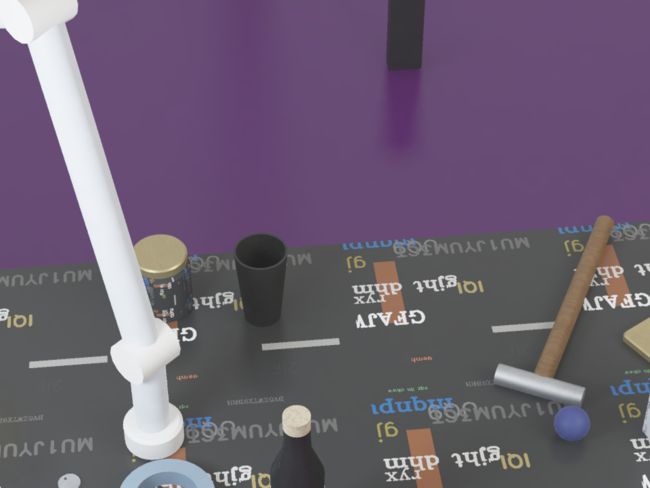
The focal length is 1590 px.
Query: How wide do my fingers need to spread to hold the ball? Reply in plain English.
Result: That'd be about 0.04 metres.
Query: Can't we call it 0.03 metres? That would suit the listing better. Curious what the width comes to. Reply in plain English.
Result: Around 0.04 metres across.
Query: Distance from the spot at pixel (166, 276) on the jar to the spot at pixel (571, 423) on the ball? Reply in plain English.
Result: About 0.54 metres apart.
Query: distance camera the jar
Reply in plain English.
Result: Depth: 2.05 metres.
